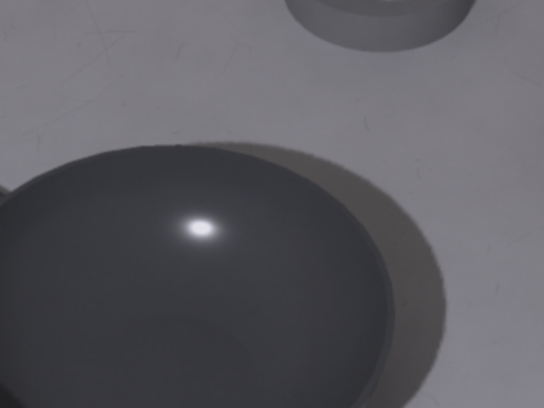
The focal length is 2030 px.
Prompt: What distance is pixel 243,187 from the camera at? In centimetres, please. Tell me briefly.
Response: Estimated at 90.8 centimeters.

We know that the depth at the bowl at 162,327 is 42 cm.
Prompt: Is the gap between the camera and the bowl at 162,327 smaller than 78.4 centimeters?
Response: Yes

